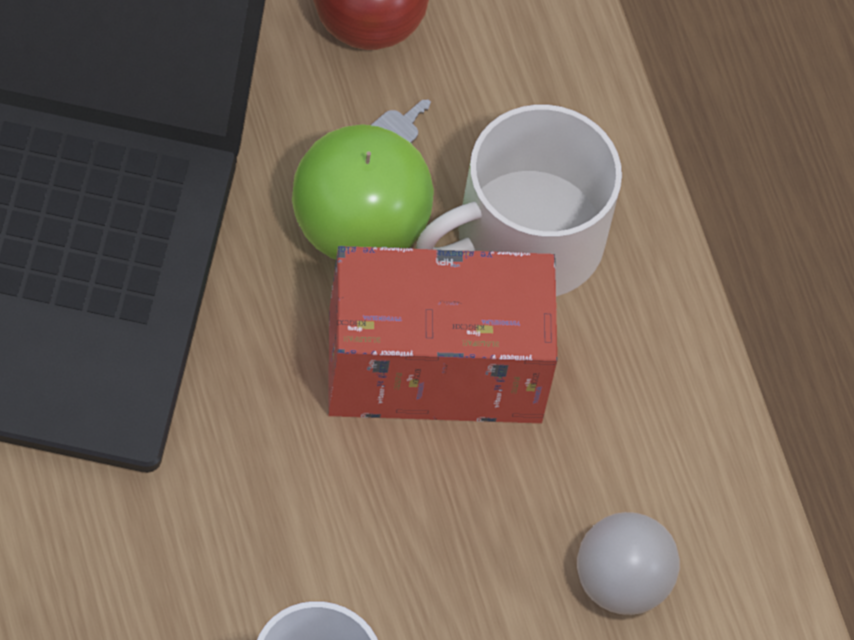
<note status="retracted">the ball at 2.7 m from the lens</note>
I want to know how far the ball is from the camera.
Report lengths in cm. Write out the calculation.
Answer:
Physical size ≈ 5.6 cm
Edges: (577, 563), (678, 563)
Apparent size = 678 − 577 = 101 px
Focal length ≈ 4170 px
Depth = focal length × physical size / apparent size = 4170 × 5.6 / 101 = 231.2 cm
